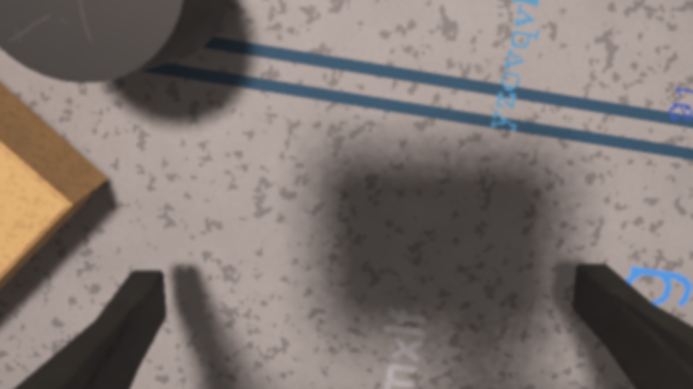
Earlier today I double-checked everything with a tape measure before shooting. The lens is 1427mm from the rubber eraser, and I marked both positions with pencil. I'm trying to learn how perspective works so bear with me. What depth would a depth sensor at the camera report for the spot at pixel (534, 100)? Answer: 129mm.
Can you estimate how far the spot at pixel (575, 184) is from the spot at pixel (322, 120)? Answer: 61mm.
